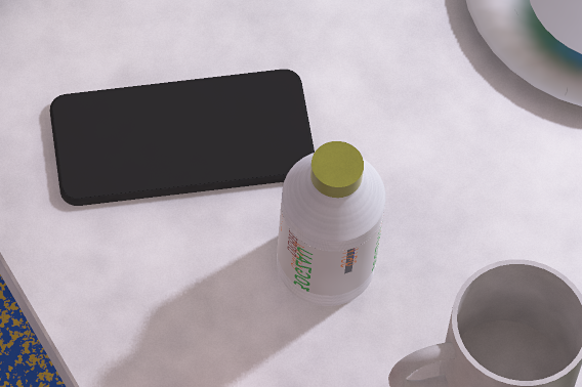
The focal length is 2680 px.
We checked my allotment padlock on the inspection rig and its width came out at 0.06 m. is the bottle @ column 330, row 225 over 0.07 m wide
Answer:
No
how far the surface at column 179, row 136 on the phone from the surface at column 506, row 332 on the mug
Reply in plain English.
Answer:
Straight-line distance, the surface at column 179, row 136 on the phone to the surface at column 506, row 332 on the mug: 0.24 m.
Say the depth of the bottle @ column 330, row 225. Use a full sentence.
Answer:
Seen from the camera, the bottle @ column 330, row 225 lies at a depth of 1.54 m.
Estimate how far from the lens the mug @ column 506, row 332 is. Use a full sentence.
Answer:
Relative to the camera, the mug @ column 506, row 332 sits at a depth of 1.61 m.
